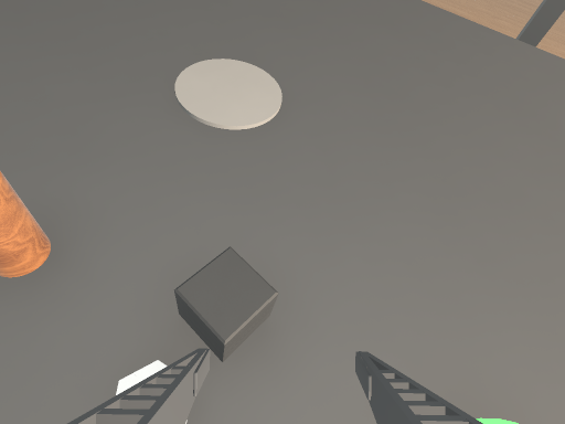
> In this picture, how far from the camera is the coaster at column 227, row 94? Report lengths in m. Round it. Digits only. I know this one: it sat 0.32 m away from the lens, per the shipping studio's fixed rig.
0.32
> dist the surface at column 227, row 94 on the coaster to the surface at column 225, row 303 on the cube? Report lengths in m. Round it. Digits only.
0.21
